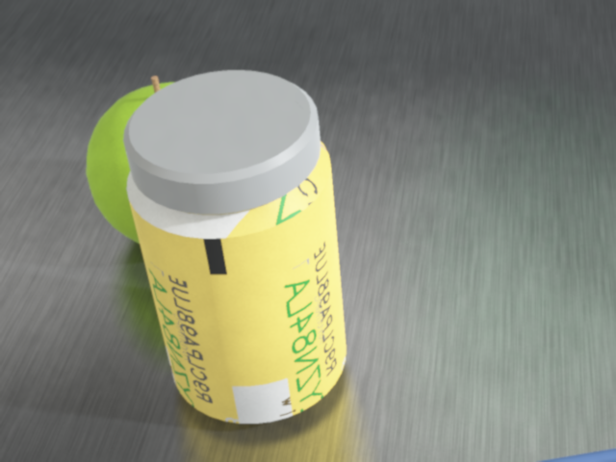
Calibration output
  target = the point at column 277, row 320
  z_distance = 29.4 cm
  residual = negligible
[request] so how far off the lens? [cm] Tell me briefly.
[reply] According to the information above, 29.4 cm.
